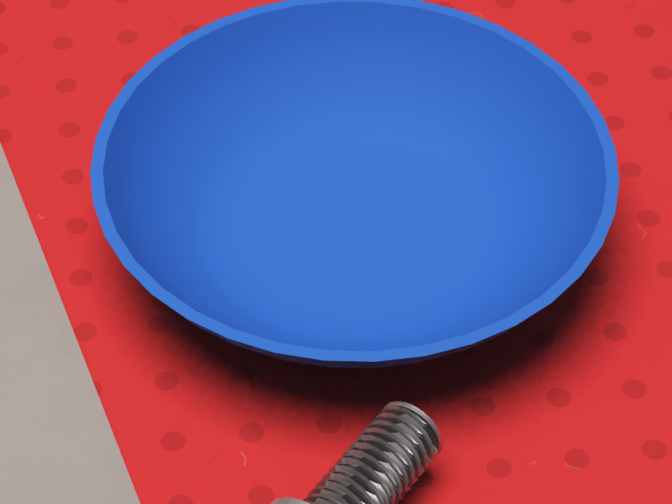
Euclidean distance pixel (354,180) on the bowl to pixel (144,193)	5.5 cm
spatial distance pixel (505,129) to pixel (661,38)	7.1 cm
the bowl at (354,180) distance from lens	47.9 cm
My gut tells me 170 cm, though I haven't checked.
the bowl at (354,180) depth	47.9 cm
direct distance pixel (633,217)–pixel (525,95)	4.1 cm
